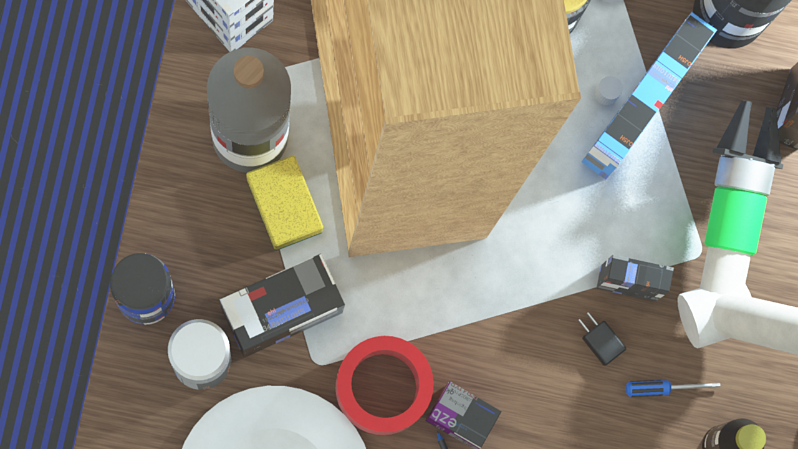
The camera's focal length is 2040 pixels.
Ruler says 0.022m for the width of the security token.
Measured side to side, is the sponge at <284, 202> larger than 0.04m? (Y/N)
Y.
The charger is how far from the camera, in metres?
2.32m.
